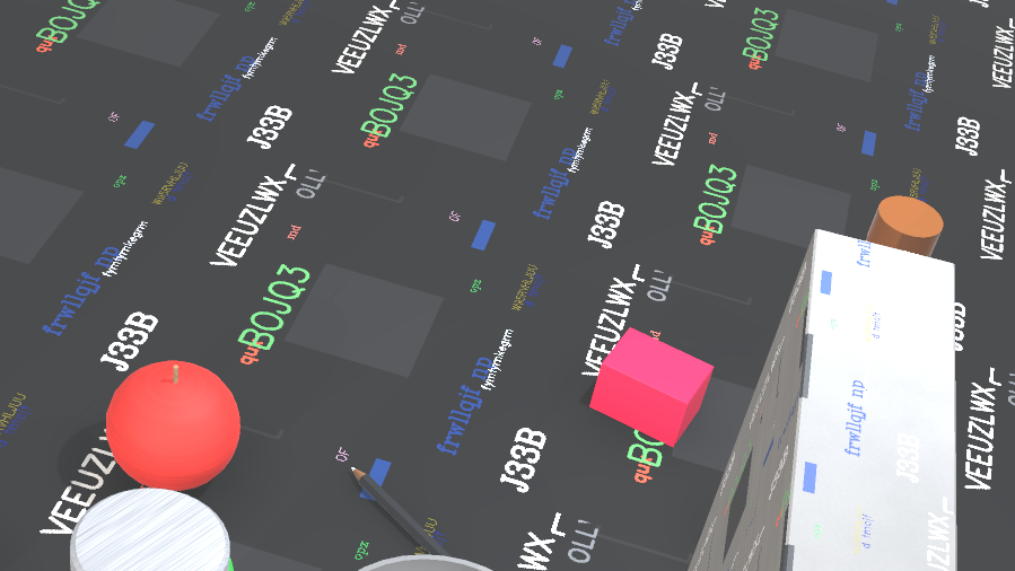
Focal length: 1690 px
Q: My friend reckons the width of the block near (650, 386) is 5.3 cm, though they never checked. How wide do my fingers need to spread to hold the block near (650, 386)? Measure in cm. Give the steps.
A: Depth ≈ 96.1 cm
Edges: (601, 363), (698, 409)
Span in the image = √((698 − 601)² + (409 − 363)²) = 107 px
True span = depth × span in the image / focal length = 96.1 × 107 / 1690 = 6.1 cm
